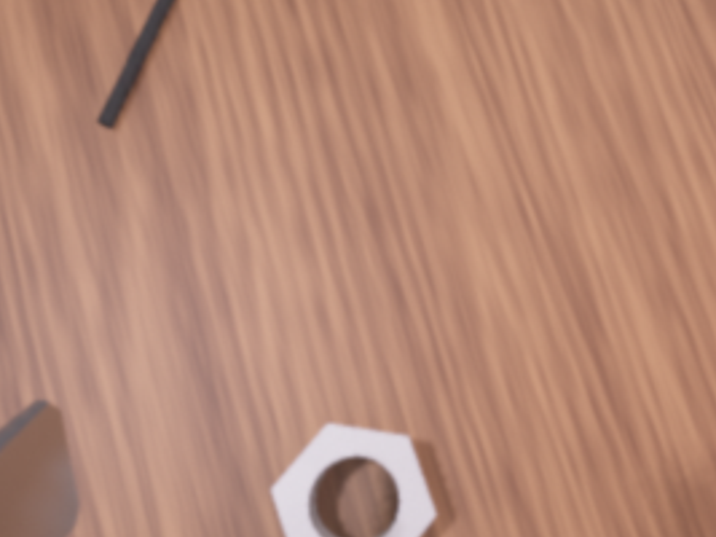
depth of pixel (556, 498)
0.208 m.
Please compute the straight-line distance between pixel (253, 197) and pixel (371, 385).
0.058 m.
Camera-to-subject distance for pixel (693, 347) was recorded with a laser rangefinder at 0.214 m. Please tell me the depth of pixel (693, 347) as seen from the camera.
0.214 m.
